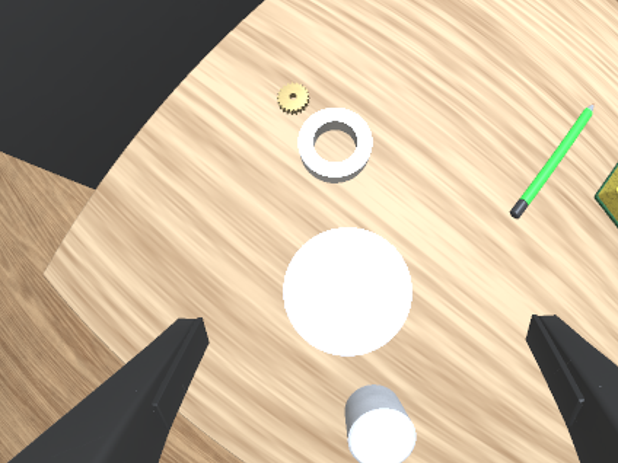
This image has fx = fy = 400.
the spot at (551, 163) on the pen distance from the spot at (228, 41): 0.293 meters
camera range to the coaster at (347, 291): 0.285 meters
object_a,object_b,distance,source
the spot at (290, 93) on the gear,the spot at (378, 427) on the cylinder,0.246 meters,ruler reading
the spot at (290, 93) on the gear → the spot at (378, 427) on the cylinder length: 0.246 meters
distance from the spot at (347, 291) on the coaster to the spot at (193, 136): 0.173 meters
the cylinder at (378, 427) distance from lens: 0.22 meters
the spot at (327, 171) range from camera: 0.28 meters
